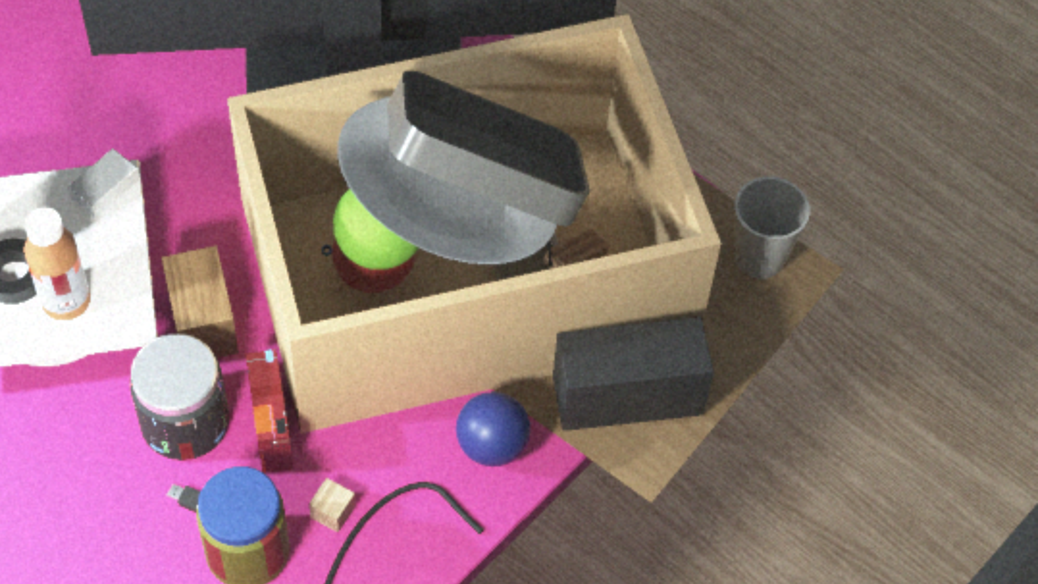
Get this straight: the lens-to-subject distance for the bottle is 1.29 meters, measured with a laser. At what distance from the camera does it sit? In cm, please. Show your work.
Distance ≈ 129.0 cm (from the question)
No estimate is needed, so the answer is 129.0 cm.
